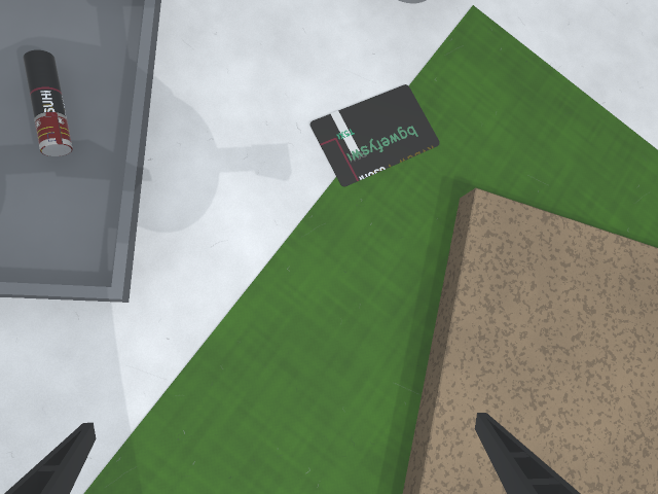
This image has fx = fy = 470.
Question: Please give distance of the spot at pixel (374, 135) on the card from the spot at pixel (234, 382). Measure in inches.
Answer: 7.8 in

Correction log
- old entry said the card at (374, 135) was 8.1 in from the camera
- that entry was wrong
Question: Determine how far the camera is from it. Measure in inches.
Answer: 13.7 in

